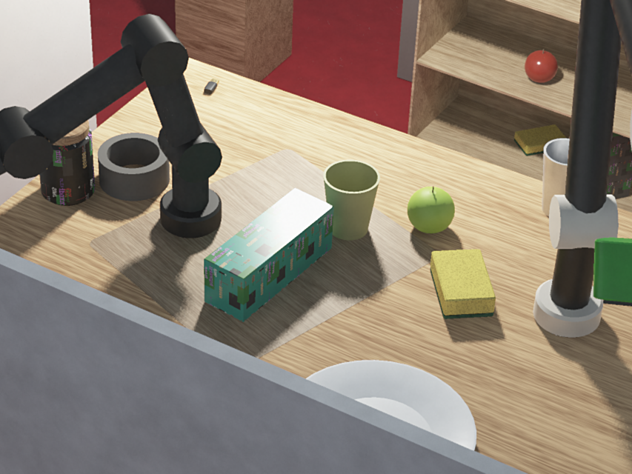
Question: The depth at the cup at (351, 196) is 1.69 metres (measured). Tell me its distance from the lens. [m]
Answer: 1.69

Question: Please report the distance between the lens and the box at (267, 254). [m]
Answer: 1.62

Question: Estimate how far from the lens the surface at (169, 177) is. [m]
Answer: 1.81

